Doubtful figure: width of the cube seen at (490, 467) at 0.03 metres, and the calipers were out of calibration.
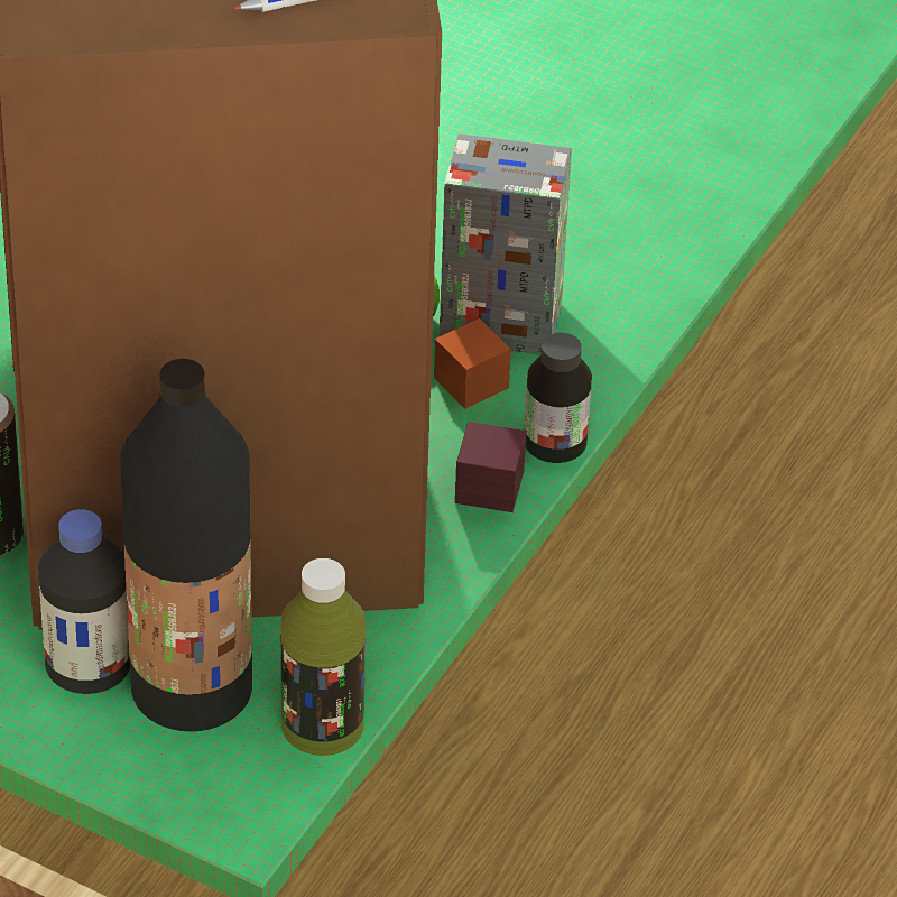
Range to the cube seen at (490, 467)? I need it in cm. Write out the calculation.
Physical size ≈ 5.0 cm
Endpoints: (456, 461), (523, 472)
Size in the image = sqrt((523 - 456)^2 + (472 - 461)^2) = 68 px
Focal length ≈ 3790 px
Distance from the camera = focal length * physical size / size in the image = 3790 * 5.0 / 68 = 278.7 cm
